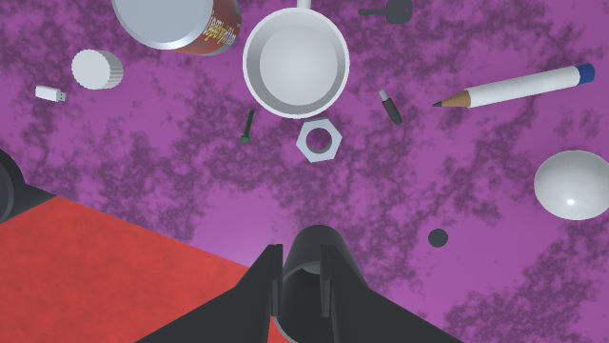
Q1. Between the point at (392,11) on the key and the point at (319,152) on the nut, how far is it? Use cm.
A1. 14.5 centimetres

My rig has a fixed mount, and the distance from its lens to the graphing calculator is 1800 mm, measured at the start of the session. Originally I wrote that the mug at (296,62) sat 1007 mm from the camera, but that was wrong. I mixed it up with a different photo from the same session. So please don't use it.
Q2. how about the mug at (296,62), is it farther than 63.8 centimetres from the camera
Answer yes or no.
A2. No

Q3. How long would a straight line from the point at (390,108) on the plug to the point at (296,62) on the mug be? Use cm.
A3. 9.9 centimetres

